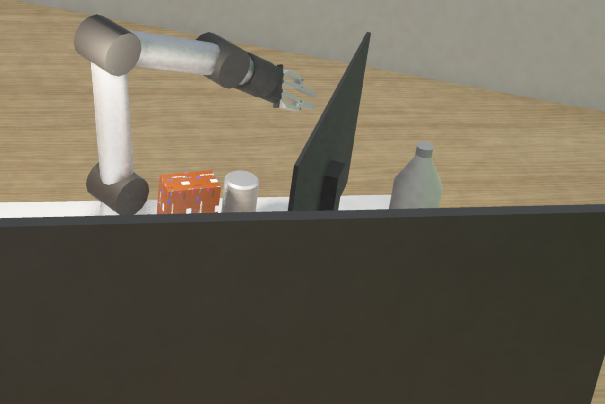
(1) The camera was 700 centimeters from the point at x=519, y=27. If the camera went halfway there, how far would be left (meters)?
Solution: It works out to 3.5 meters.
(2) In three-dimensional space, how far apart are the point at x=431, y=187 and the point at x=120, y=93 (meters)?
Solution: I get 0.77 meters.
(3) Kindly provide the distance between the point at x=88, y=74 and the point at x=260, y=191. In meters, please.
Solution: Straight line: 1.22 meters.
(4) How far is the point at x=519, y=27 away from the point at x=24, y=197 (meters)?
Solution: 2.57 meters
